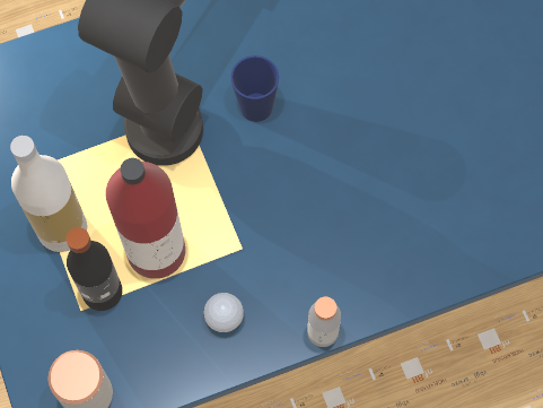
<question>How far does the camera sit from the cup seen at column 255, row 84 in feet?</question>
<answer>6.2</answer>
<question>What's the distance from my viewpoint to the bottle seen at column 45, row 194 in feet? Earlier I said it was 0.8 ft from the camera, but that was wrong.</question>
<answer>5.4</answer>
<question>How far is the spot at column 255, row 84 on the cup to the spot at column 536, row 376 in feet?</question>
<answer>3.2</answer>
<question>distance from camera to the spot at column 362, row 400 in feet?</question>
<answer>8</answer>
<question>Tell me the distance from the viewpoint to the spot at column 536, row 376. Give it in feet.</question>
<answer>8.1</answer>
